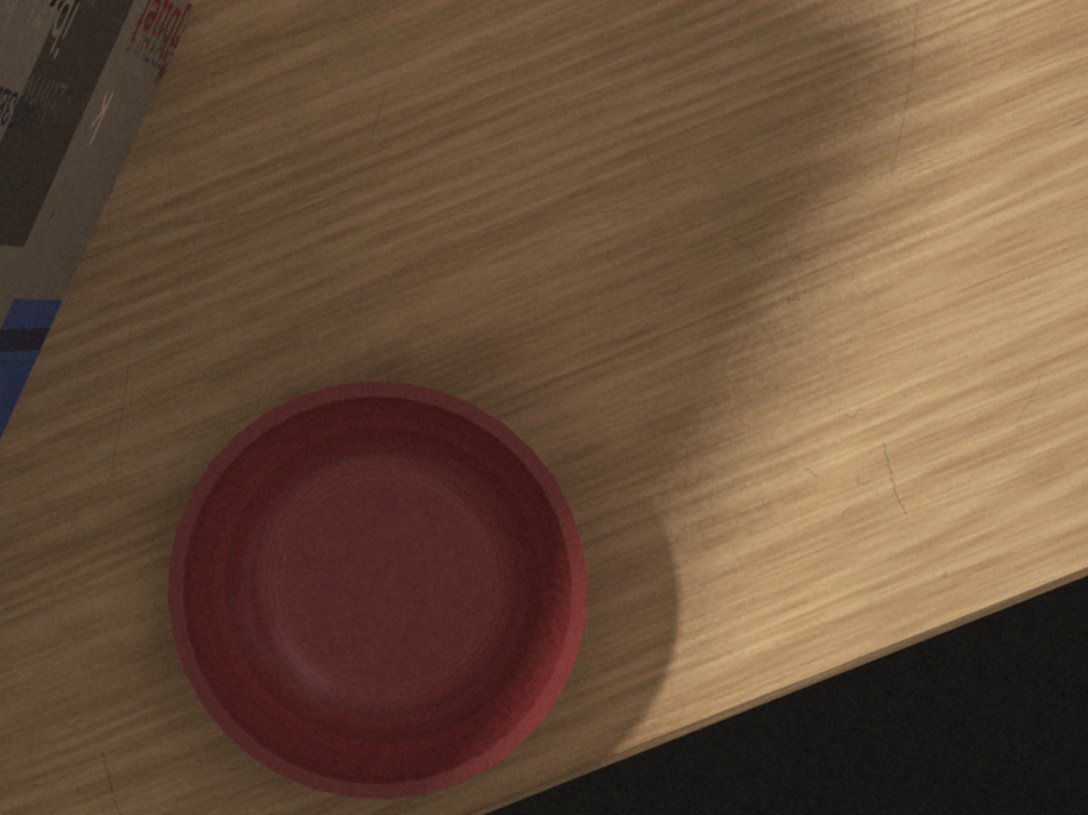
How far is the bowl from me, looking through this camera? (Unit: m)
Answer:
0.505 m
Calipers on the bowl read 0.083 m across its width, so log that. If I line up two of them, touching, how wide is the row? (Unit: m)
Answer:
0.166 m
